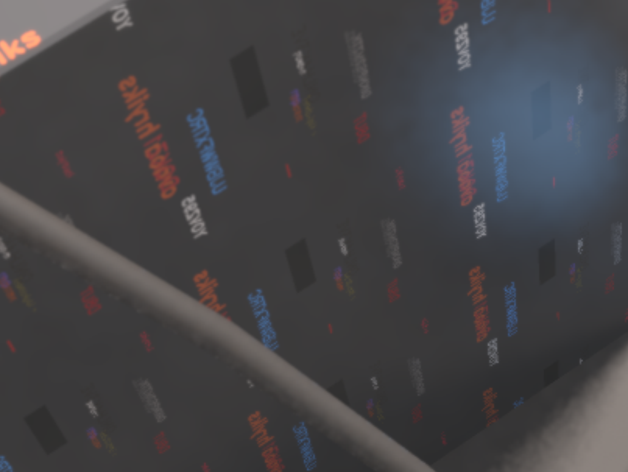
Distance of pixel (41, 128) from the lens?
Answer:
0.24 m
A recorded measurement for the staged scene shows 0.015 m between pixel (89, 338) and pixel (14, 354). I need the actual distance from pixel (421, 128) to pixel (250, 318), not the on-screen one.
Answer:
0.048 m
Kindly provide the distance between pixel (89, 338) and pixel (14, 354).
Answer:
0.015 m
